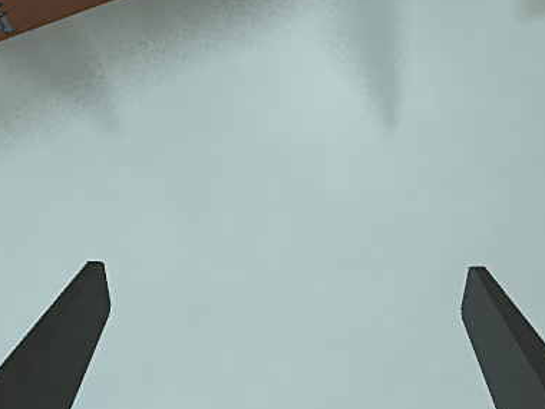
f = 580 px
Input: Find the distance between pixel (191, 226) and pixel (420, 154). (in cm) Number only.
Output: 7.7
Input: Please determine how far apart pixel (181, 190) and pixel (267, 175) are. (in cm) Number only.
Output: 2.8
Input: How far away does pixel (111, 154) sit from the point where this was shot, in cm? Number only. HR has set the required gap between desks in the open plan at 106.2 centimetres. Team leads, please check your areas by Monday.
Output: 18
